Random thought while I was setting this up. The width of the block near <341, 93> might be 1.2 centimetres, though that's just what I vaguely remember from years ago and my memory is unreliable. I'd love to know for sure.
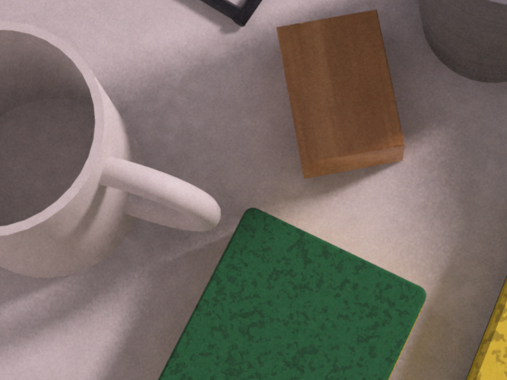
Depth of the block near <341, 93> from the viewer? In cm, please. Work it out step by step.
Real size ≈ 3.8 cm
Opposite edges: (290, 103), (392, 84)
Apparent size = √((392 - 290)² + (103 - 84)²) = 104 px
Focal length ≈ 1280 px
Distance from the camera = focal length · real size / apparent size = 1280 · 3.8 / 104 = 46.8 cm
